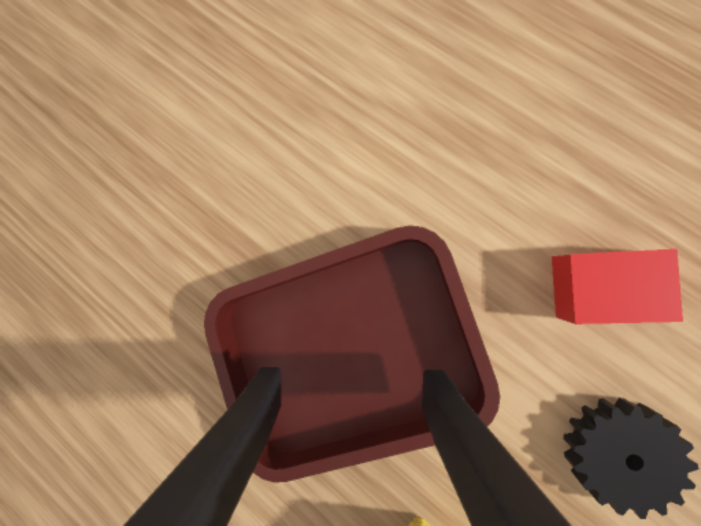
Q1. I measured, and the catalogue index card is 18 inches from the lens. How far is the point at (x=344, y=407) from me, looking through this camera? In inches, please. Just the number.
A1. 6.9

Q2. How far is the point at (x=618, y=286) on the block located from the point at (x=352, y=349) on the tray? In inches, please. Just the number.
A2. 4.7

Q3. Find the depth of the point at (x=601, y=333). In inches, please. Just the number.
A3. 6.2

